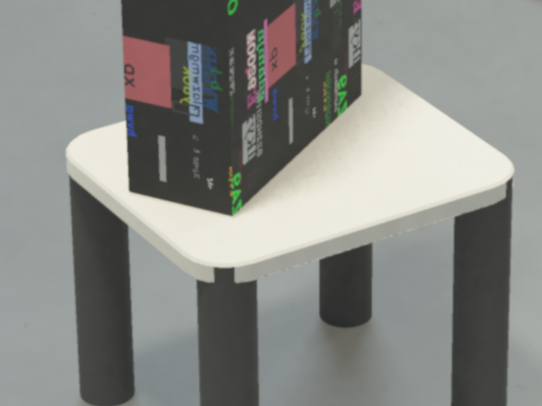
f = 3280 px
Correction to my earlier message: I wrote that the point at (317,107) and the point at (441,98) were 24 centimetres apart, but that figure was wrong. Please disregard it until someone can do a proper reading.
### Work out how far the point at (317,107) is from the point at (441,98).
The vector from the point at (317,107) to the point at (441,98) has a length of 26.4 centimetres.

